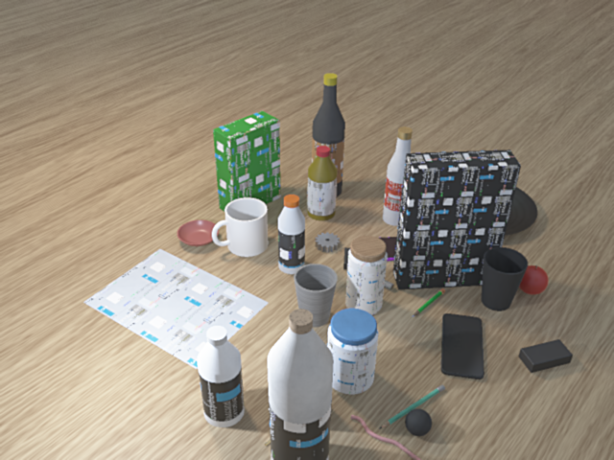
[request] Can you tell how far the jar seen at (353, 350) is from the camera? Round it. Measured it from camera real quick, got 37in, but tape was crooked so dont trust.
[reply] The camera is 42in from the jar seen at (353, 350).
